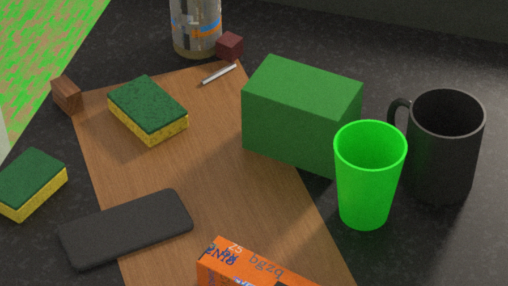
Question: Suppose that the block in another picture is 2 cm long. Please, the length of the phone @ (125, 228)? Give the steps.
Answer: Distance from the camera ≈ 119.9 cm
Edge pixels: (64, 250), (184, 206)
Size in the image = √((184 − 64)² + (250 − 206)²) = 128 px
Focal length ≈ 1020 px
Real size = distance from the camera × size in the image / focal length = 119.9 × 128 / 1020 = 15.0 cm
